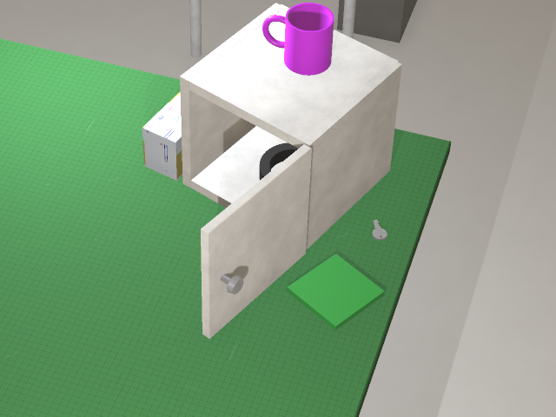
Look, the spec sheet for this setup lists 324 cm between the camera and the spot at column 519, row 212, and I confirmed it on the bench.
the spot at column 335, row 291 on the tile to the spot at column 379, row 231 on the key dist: 15 cm
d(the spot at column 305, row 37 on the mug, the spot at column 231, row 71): 13 cm
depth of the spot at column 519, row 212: 324 cm
